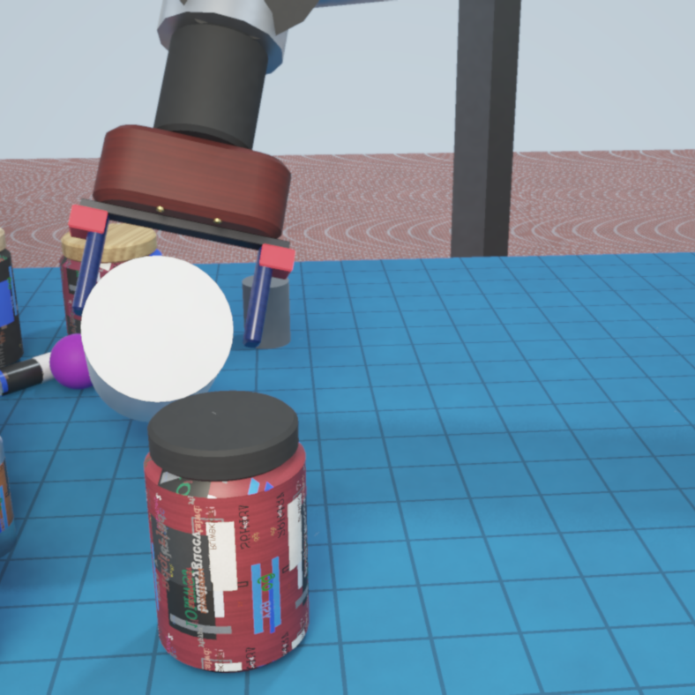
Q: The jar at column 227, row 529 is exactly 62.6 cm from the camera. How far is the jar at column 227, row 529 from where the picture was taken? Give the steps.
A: Distance from the camera ~ 62.6 cm, as given
So the depth is 62.6 cm.
